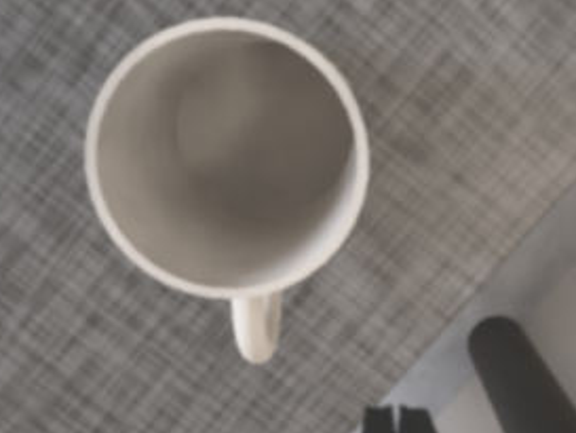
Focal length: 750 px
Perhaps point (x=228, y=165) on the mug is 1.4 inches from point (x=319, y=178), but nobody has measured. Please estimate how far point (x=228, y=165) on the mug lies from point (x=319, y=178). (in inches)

Around 1.6 inches

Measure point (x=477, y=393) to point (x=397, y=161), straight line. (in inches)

Around 33 inches

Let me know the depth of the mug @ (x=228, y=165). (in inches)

Around 12.9 inches

